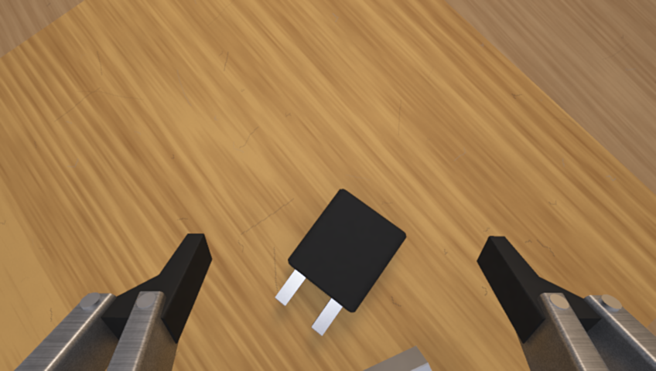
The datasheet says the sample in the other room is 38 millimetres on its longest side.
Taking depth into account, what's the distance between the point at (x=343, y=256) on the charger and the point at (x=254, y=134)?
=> approximately 84 millimetres
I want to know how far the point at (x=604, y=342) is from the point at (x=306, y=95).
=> approximately 157 millimetres
